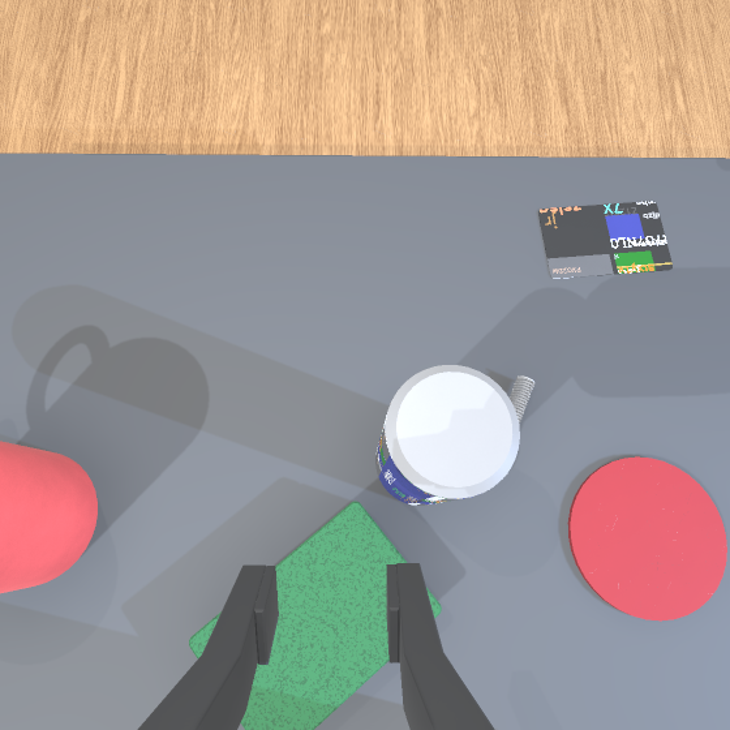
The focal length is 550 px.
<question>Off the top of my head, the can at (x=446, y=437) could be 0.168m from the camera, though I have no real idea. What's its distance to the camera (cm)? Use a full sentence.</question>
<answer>Relative to the camera, the can at (x=446, y=437) sits at a depth of 21cm.</answer>
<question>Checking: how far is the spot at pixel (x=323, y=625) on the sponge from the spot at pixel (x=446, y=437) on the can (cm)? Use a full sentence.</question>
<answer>Going straight from the spot at pixel (x=323, y=625) on the sponge to the spot at pixel (x=446, y=437) on the can covers 14.4cm.</answer>
